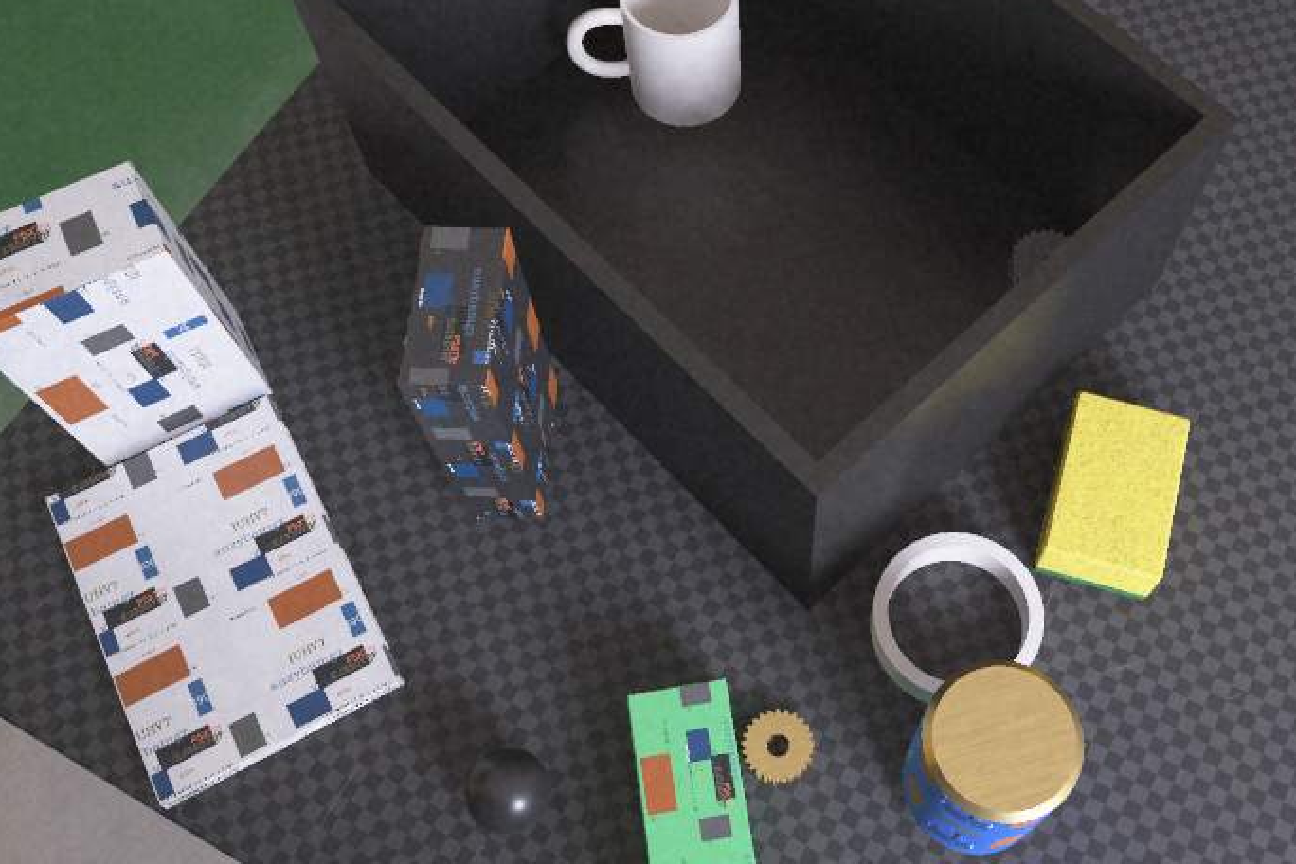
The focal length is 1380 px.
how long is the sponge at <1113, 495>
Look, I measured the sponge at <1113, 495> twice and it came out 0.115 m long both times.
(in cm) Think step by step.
Real span ≈ 11.5 cm (from the question)
So the length is 11.5 cm.
